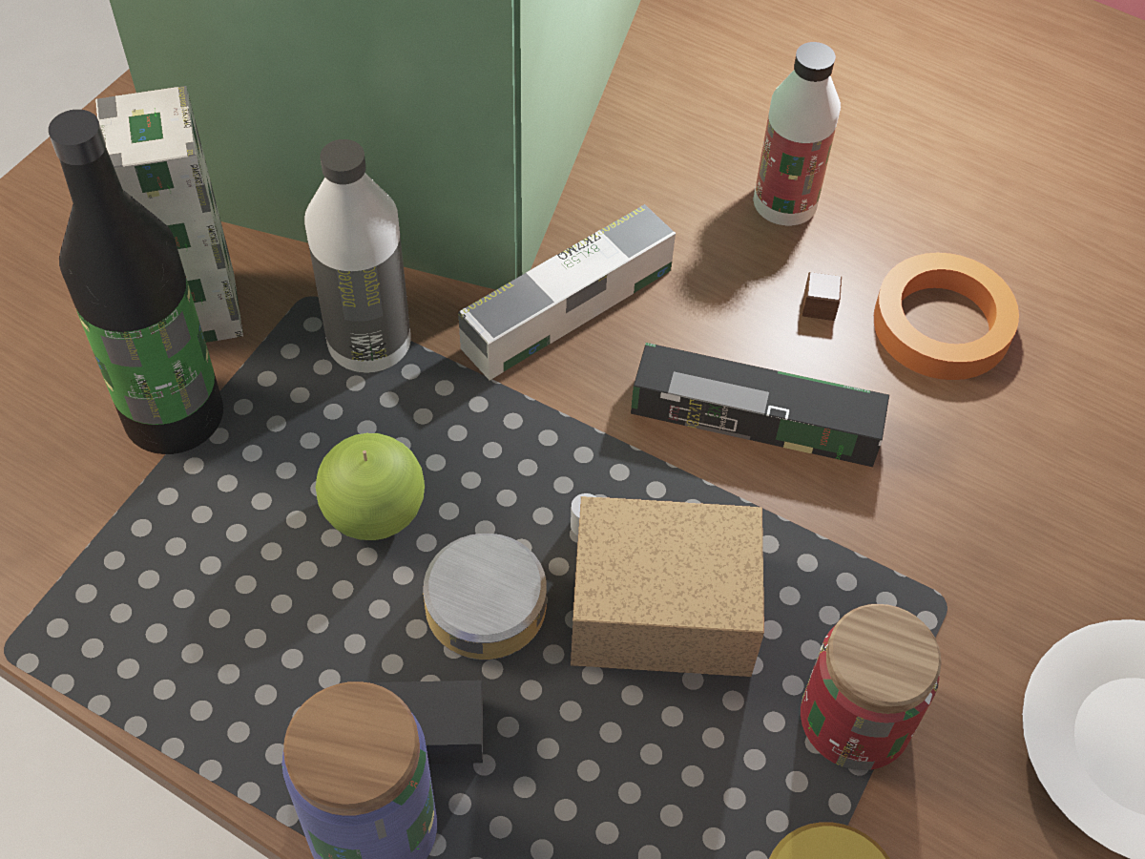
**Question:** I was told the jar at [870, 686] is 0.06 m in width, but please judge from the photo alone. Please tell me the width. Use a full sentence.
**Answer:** Measured across, the jar at [870, 686] comes to 0.07 m.

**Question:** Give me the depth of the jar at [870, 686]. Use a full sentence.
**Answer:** The camera is separated from the jar at [870, 686] by 0.92 m.

